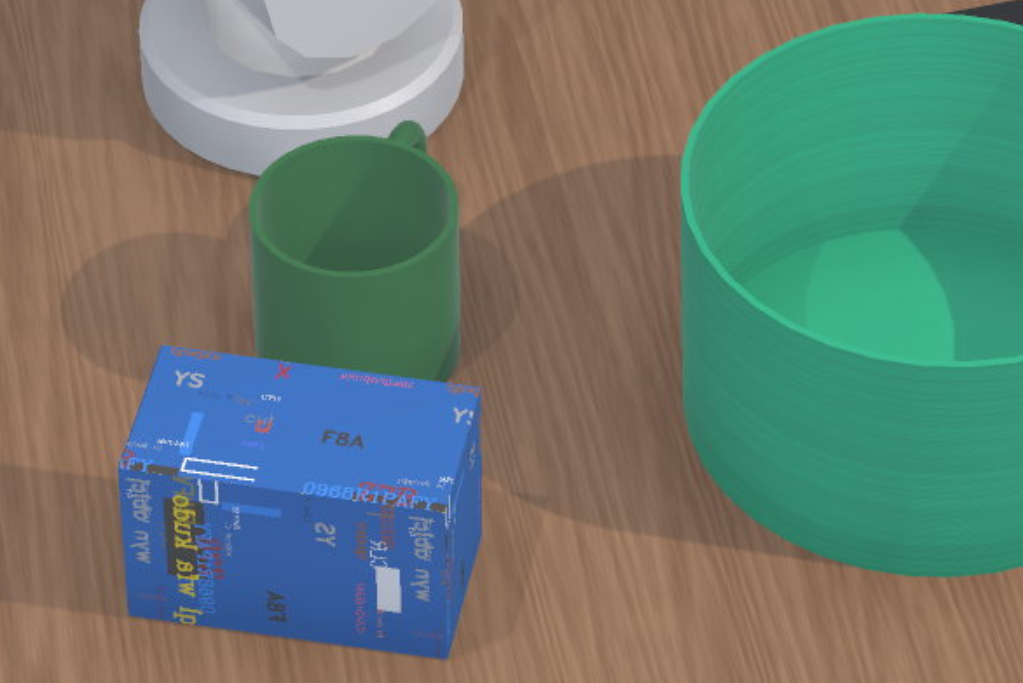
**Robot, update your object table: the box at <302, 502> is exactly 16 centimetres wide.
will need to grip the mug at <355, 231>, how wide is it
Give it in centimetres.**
9 centimetres

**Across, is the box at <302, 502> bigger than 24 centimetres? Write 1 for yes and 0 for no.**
0

